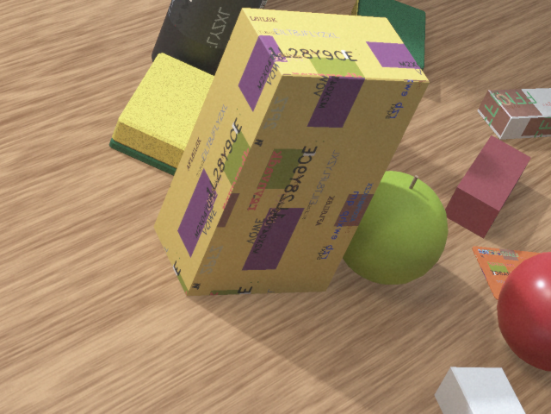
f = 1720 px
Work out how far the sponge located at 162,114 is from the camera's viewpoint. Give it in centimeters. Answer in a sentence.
I'd say 115.5 centimetres.

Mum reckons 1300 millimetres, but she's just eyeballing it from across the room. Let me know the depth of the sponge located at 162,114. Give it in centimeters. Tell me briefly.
Approximately 115.5 centimetres.

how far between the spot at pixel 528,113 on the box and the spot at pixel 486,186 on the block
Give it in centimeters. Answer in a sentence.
That's roughly 13.1 centimetres.

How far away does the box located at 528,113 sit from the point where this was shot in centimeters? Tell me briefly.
Estimated at 134.2 centimetres.

